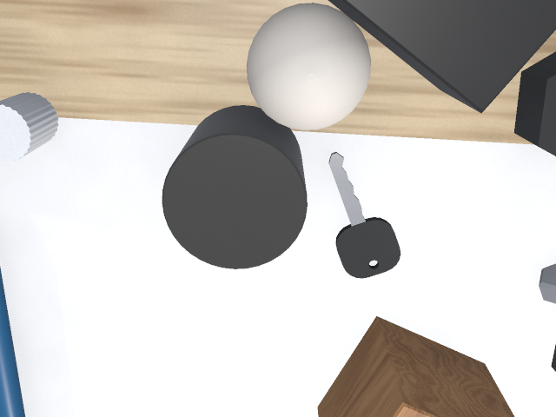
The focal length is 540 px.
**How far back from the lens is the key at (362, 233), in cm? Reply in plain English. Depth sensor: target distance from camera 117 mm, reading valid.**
It's 11.7 cm away.

